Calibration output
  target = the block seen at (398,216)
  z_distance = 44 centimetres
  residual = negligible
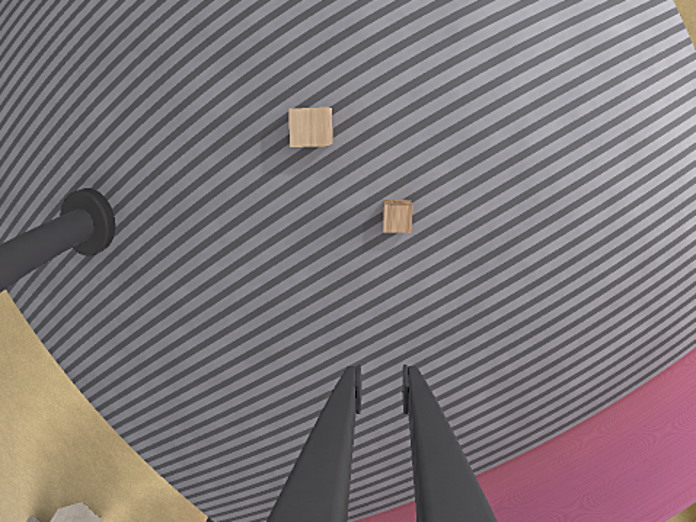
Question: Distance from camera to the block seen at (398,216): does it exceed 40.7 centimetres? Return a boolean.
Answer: True

